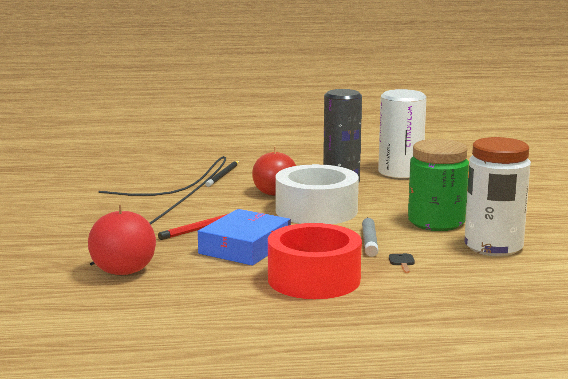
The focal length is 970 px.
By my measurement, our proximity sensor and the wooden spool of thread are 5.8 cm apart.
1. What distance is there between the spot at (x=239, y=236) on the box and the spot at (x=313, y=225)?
8.8 cm
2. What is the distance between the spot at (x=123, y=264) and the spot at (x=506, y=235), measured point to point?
43.8 cm
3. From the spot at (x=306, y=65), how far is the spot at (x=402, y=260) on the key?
119.2 cm
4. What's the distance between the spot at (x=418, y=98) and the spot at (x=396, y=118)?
4.3 cm
